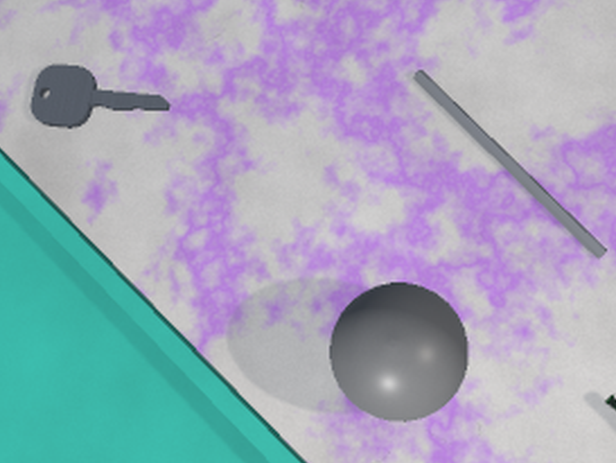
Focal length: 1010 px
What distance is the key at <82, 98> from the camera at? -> 35.4 centimeters
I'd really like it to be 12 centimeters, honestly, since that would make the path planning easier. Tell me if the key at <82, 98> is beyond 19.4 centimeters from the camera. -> yes
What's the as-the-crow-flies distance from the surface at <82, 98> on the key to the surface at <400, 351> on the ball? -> 15.2 centimeters
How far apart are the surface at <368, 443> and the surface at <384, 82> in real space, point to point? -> 11.9 centimeters
